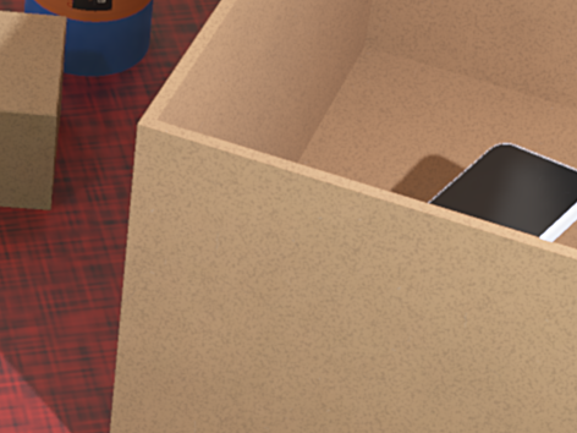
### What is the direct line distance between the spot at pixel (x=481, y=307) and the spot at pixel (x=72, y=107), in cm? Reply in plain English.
About 43.1cm.

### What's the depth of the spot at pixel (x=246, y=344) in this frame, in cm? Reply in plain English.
Close to 115.2cm.

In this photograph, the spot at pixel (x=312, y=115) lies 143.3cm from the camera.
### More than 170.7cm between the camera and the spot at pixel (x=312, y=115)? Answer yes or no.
no

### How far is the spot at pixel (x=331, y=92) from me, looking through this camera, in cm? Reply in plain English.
The depth is 146.9cm.

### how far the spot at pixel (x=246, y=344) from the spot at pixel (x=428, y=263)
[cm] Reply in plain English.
It comes to 11cm.

